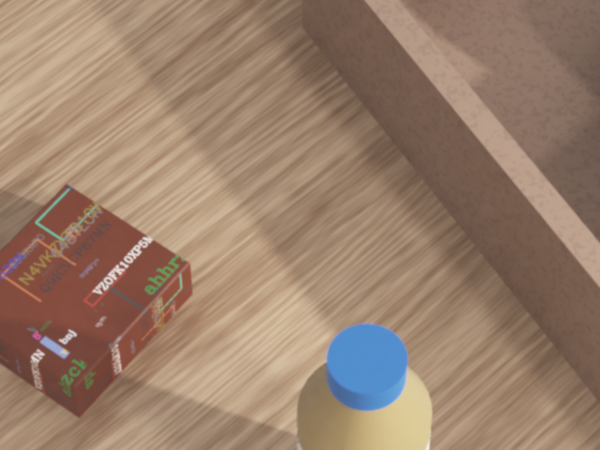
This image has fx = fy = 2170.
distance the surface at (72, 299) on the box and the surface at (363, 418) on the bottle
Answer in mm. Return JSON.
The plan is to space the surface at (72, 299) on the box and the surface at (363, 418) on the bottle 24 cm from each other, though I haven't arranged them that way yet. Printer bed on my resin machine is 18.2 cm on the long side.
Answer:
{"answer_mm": 182}
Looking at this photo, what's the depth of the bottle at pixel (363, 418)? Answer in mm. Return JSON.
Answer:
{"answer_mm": 808}
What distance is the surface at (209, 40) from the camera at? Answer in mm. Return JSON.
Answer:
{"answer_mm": 1051}
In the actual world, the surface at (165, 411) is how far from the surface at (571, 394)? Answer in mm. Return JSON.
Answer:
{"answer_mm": 177}
